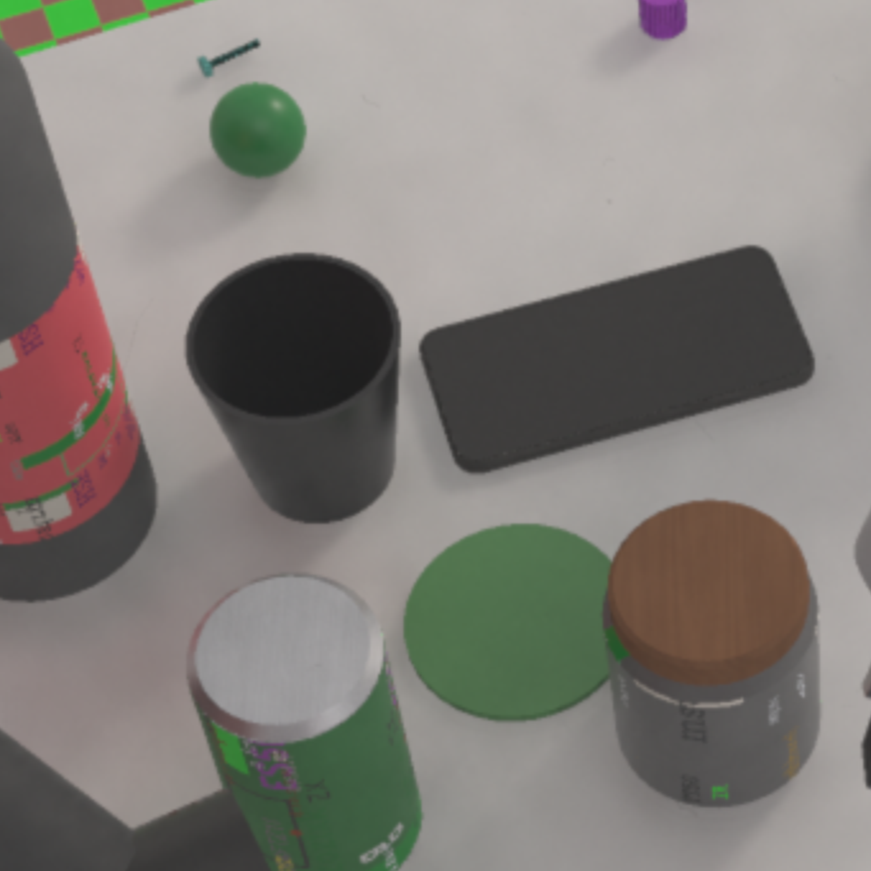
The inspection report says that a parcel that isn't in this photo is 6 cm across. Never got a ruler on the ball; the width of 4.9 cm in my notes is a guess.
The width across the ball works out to 3.8 cm.
